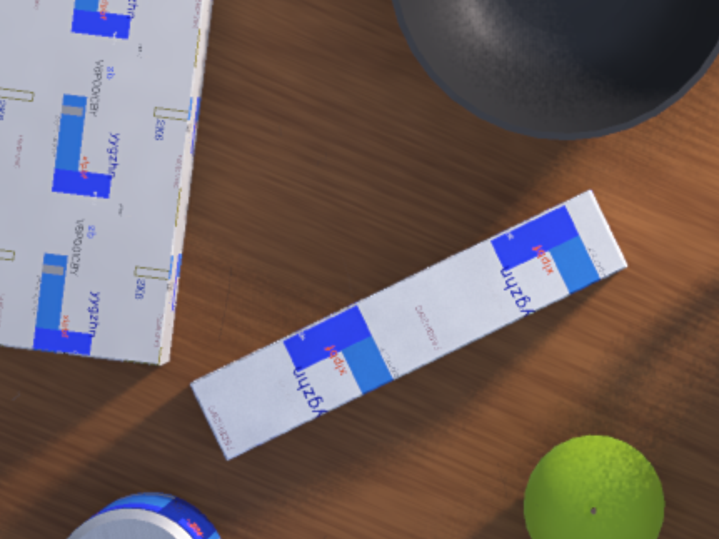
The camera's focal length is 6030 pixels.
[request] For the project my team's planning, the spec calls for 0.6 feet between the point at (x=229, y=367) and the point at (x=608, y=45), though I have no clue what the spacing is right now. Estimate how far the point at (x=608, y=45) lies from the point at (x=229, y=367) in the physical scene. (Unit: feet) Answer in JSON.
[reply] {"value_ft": 0.7}
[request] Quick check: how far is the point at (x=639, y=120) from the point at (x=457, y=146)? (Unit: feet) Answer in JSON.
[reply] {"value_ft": 0.3}
